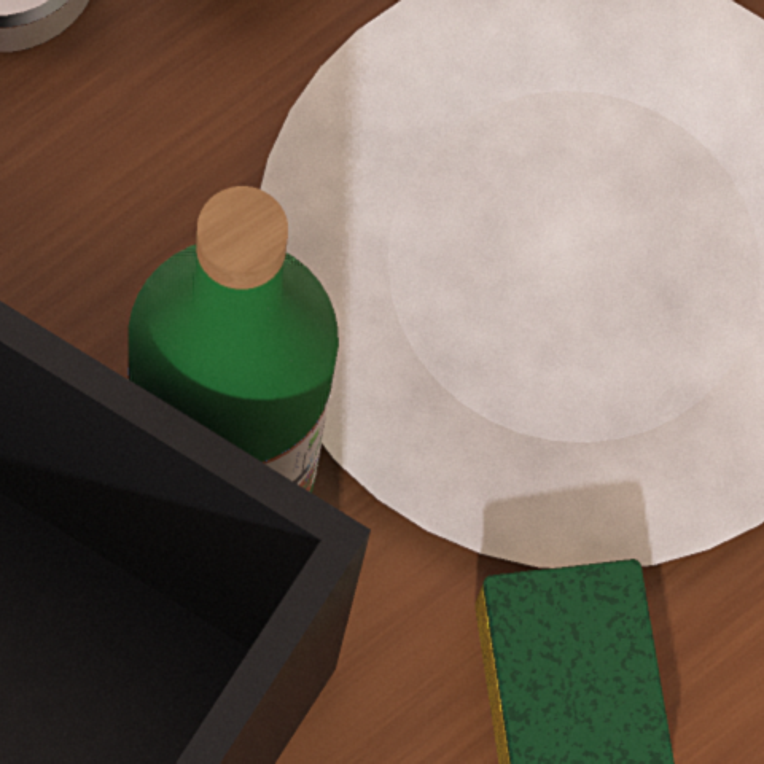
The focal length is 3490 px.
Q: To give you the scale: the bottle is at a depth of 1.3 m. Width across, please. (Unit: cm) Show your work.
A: Distance = 130.0 cm (from the question)
Opposite edges: (161, 264), (333, 370)
Span in pixels = sqrt((333 - 161)^2 + (370 - 264)^2) = 202 px
True span = distance * span in pixels / focal length = 130.0 * 202 / 3490 = 7.5 cm
